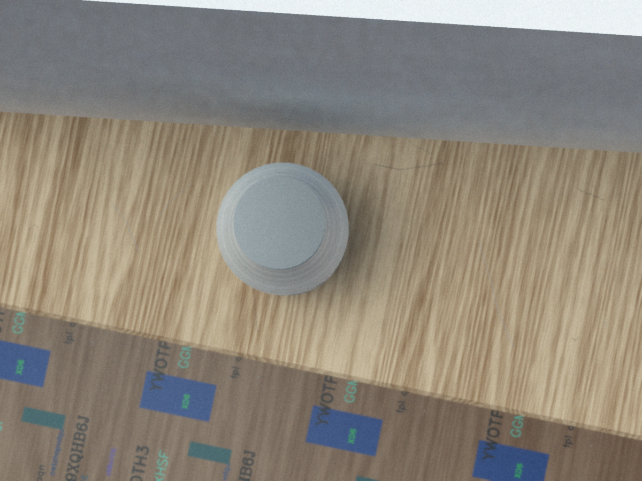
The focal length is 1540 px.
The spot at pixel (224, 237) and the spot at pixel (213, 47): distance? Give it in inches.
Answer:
4.6
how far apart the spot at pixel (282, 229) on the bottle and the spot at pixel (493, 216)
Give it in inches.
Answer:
6.1
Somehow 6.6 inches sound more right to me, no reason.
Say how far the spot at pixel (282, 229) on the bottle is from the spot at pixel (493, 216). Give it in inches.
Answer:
6.1
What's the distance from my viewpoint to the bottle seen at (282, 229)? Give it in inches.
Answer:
19.8
